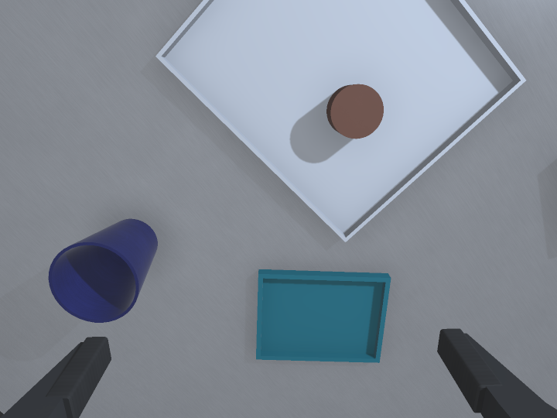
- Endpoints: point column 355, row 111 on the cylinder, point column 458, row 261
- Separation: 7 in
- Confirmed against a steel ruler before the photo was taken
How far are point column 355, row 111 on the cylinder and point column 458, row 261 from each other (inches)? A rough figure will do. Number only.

7

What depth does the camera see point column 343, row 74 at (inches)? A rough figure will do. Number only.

12

